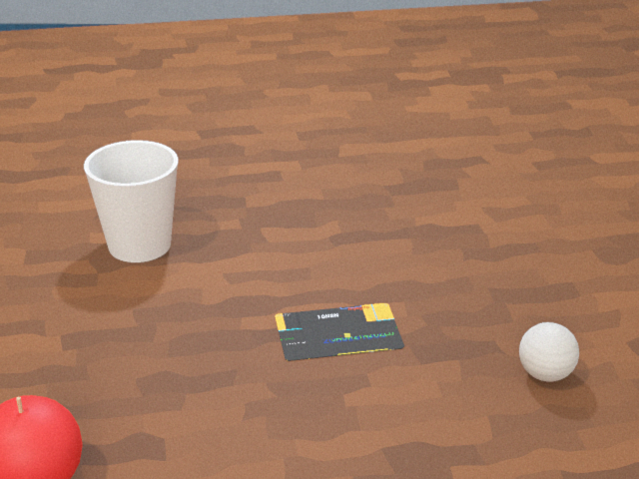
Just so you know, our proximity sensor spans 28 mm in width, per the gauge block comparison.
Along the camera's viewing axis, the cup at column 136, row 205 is 780 mm out.
